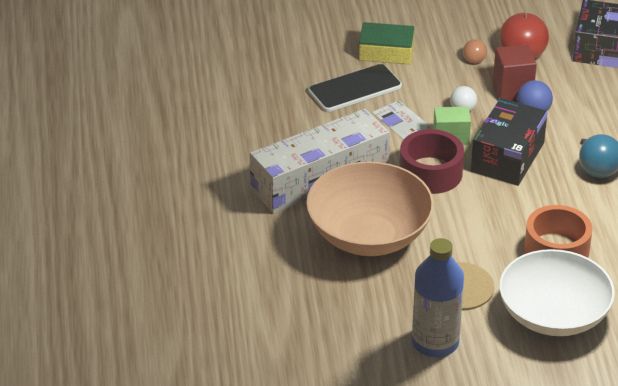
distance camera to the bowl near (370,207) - 2.82 m
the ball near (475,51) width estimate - 0.04 m
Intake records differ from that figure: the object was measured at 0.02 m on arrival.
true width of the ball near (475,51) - 0.02 m
